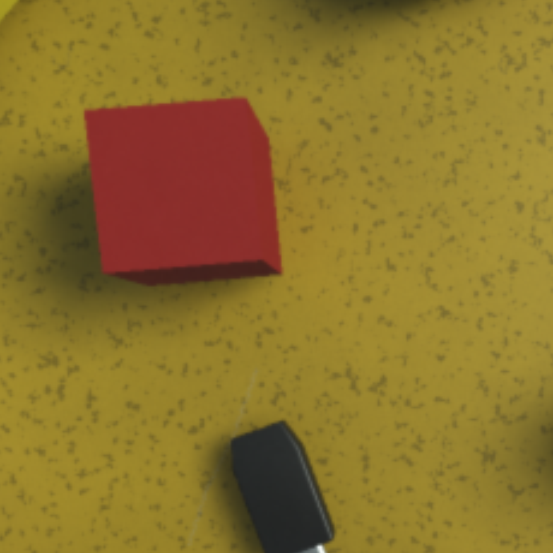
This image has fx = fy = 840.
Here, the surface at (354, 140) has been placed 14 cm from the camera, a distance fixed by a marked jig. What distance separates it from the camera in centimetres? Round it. 14 cm
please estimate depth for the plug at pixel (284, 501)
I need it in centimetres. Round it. 13 cm
